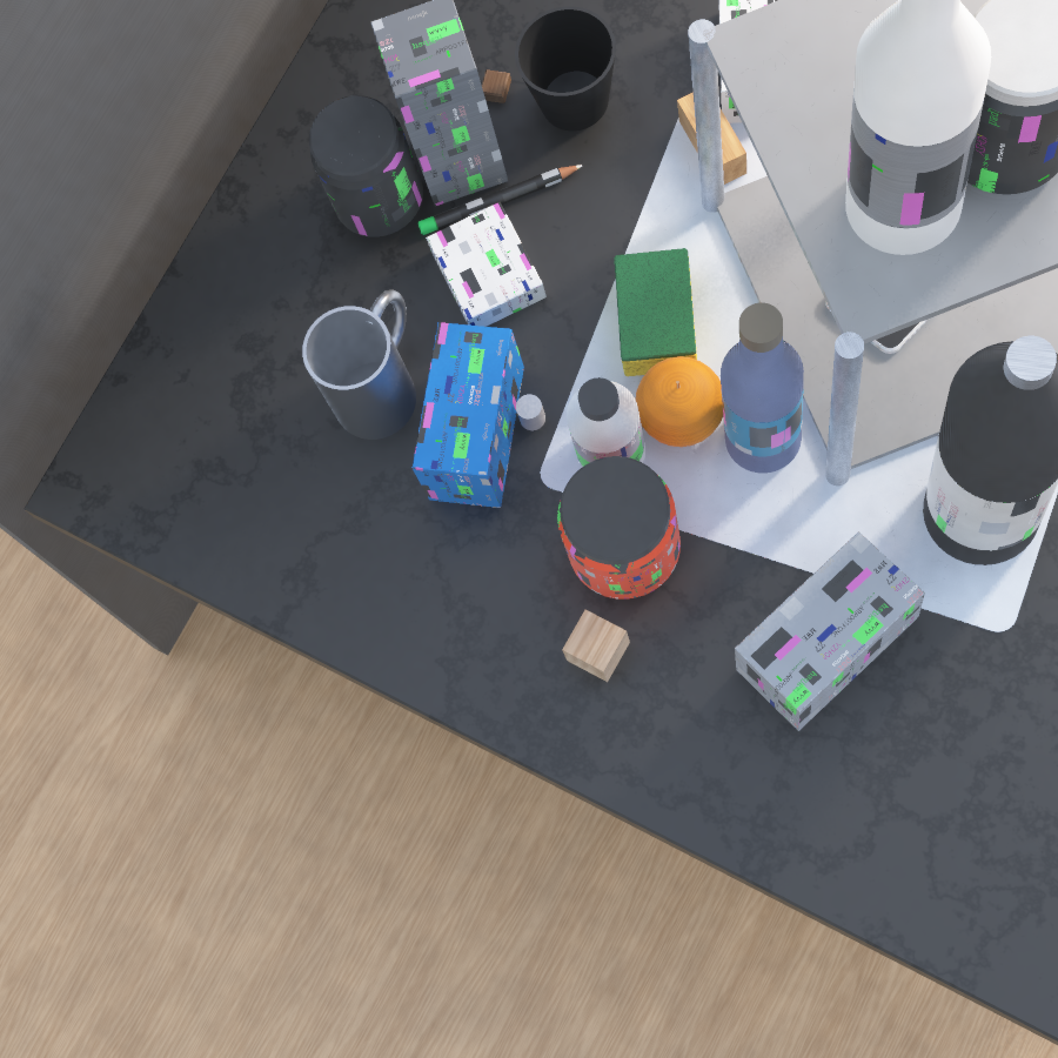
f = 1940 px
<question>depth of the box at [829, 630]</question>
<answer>around 1.4 m</answer>
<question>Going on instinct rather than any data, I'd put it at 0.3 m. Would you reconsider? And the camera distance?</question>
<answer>around 1.4 m</answer>
